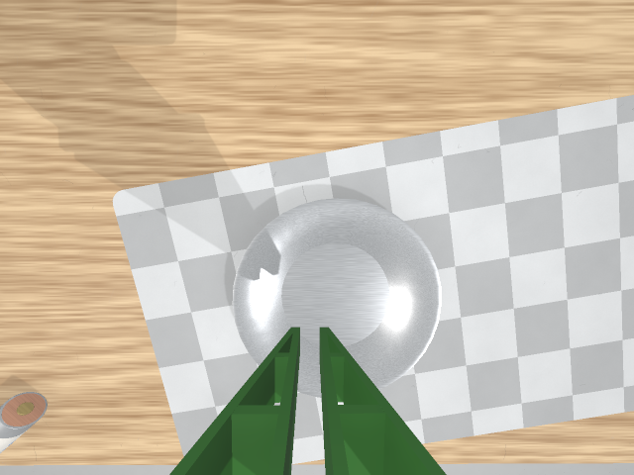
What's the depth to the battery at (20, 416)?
18 cm
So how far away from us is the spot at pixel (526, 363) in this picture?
19.3 cm
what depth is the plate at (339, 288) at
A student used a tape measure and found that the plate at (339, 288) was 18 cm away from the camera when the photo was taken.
18 cm
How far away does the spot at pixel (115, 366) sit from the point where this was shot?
19.3 cm
